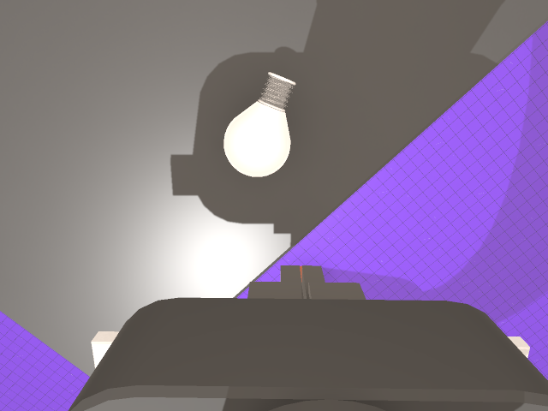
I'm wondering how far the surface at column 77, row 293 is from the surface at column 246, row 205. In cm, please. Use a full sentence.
The straight-line distance between the surface at column 246, row 205 and the surface at column 77, row 293 is 9.7 cm.
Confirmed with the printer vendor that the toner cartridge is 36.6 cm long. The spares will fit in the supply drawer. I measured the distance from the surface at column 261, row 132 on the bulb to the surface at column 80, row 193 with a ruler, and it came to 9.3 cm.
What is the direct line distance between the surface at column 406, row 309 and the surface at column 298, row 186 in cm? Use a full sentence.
The surface at column 406, row 309 and the surface at column 298, row 186 are 8.8 cm apart.
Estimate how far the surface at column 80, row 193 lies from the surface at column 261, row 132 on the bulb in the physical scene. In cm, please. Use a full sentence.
As the crow flies, the surface at column 261, row 132 on the bulb to the surface at column 80, row 193 is 9.3 cm.
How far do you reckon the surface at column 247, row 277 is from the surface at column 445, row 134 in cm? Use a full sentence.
The 3D distance between the surface at column 247, row 277 and the surface at column 445, row 134 comes to 77.3 cm.
